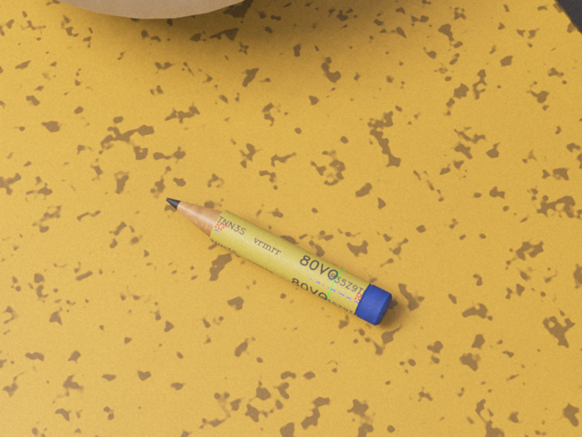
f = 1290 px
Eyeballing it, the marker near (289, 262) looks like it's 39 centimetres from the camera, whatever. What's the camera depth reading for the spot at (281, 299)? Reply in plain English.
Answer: Maybe 51 centimetres.
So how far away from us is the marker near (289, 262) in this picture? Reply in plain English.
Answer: The camera is 50.2 centimetres from the marker near (289, 262).
